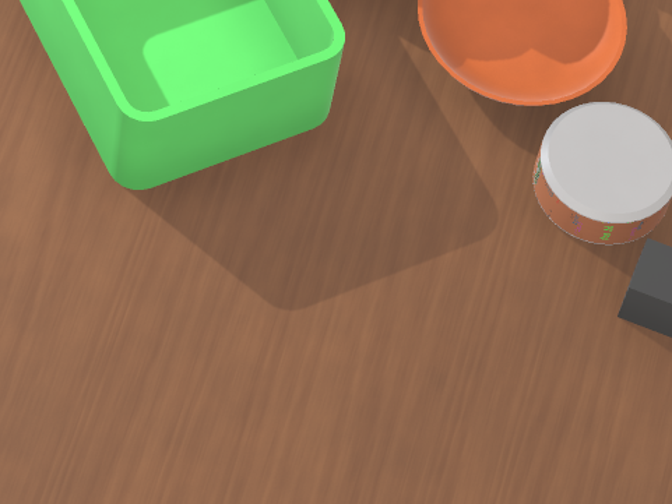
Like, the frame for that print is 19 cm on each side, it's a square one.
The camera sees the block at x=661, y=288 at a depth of 184 cm.
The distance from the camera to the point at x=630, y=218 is 187 cm.
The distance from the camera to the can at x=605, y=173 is 188 cm.
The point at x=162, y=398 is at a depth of 181 cm.
